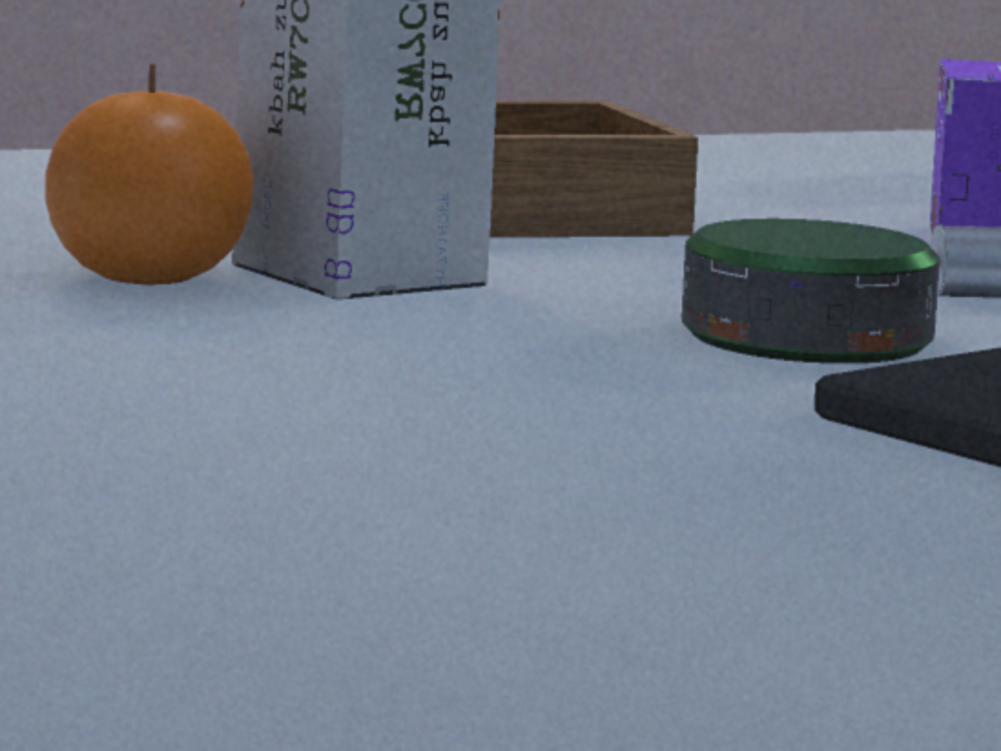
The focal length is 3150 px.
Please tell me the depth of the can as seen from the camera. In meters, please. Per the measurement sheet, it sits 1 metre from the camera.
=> 1
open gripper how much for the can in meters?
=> 0.08
